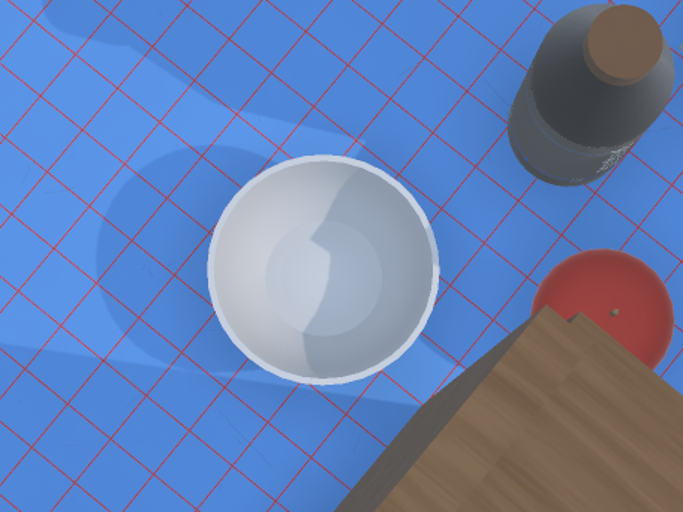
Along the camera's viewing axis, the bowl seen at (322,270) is 85.9cm out.
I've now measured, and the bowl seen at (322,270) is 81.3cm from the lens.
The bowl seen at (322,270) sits 81.3cm from the camera.
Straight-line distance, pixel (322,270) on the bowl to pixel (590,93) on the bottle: 17.7cm.
